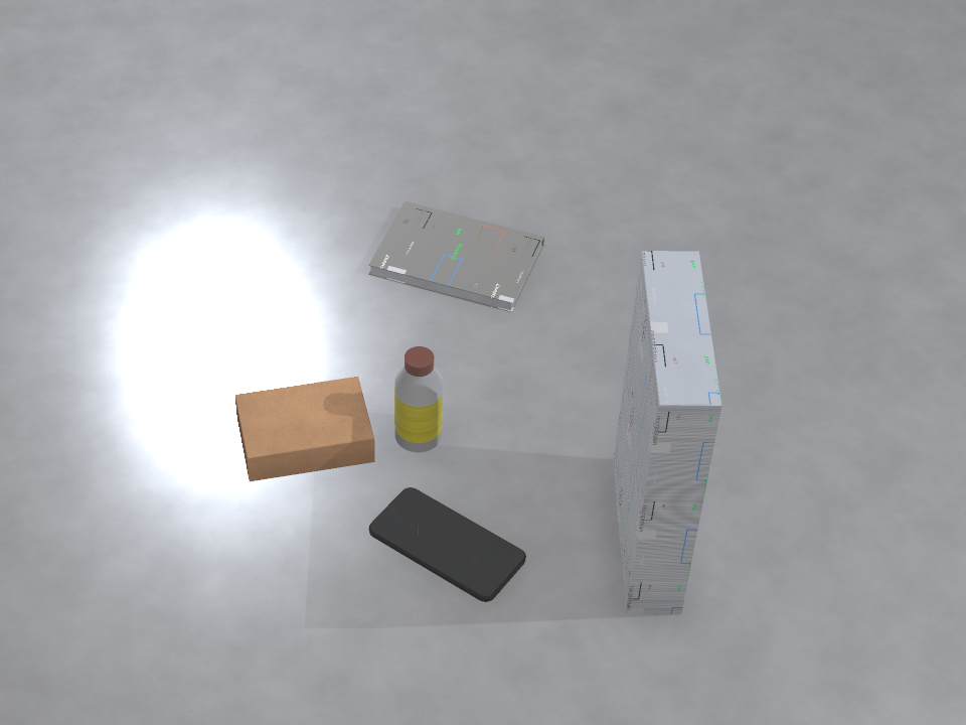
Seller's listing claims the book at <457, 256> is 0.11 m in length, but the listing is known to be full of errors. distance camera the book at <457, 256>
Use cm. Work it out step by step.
Physical size ~ 17.5 cm
Edge pixels: (384, 236), (528, 274)
Size in the image = sqrt((528 - 384)**2 + (274 - 236)**2) = 149 px
Focal length ~ 1800 px
Depth = focal length * physical size / size in the image = 1800 * 17.5 / 149 = 211.4 cm
